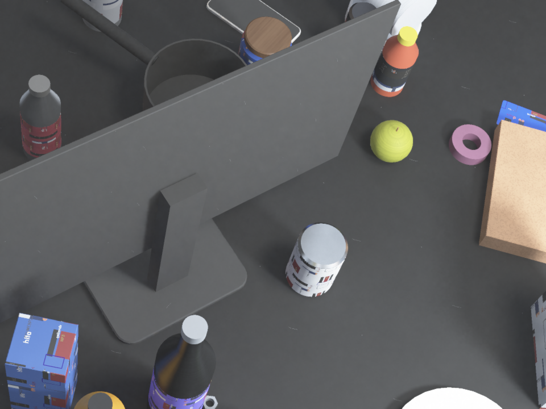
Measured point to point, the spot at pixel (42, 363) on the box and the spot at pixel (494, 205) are 0.78 m apart.
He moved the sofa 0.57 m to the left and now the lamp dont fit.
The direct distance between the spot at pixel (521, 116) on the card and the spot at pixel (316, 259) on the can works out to 0.53 m.
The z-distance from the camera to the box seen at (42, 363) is 1.33 m.
